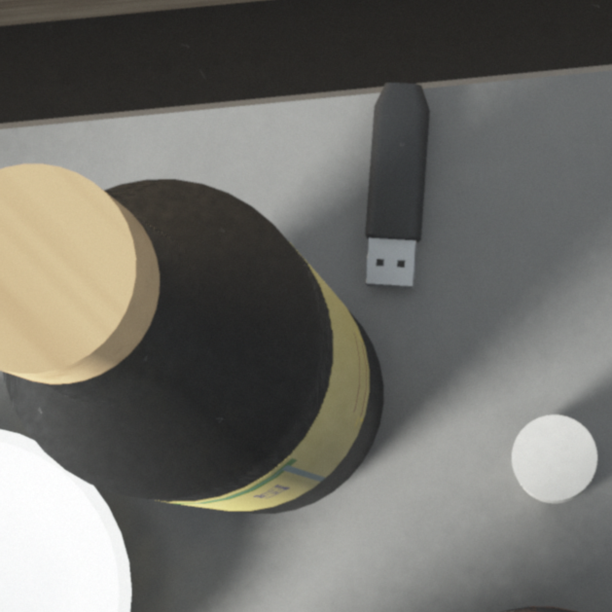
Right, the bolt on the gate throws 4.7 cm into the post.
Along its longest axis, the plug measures 5.2 cm.
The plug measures 1.4 cm across.
